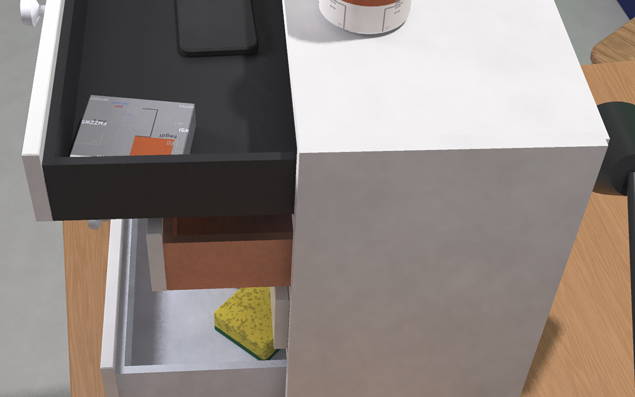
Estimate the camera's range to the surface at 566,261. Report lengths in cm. About 82.9 centimetres.
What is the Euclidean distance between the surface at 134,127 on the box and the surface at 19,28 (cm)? It's about 237.1 centimetres.
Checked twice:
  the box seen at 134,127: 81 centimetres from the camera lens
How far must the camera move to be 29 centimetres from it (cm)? Going by the figure you gave, it's 52 centimetres.
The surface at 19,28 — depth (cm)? Depth: 301.2 centimetres.
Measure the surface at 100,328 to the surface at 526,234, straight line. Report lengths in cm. 56 centimetres
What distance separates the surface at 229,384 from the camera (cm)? 95.9 centimetres.
